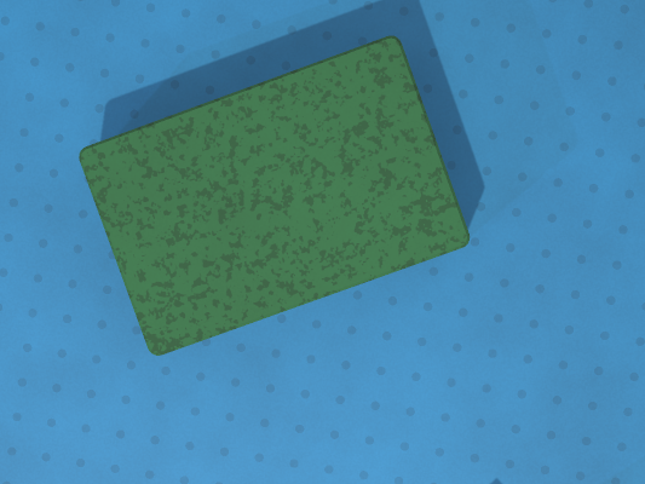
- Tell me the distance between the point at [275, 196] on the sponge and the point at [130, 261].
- 2 in
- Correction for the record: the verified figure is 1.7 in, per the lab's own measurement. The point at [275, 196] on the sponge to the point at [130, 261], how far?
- 1.7 in
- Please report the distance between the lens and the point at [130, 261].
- 13.4 in
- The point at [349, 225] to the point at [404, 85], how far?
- 1.6 in
